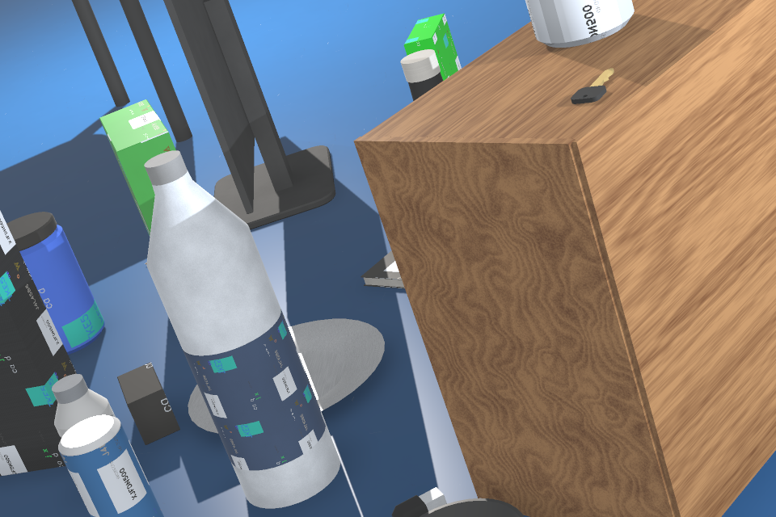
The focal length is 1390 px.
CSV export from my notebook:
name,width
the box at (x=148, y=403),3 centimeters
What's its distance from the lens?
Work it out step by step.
Actual size: about 3.0 cm (from the question)
Opposite edges: (130, 411), (165, 396)
Apparent size = sqrt((165 - 130)^2 + (411 - 396)^2) = 38 px
Distance = focal length * actual size / apparent size = 1390 * 3.0 / 38 = 109.7 cm
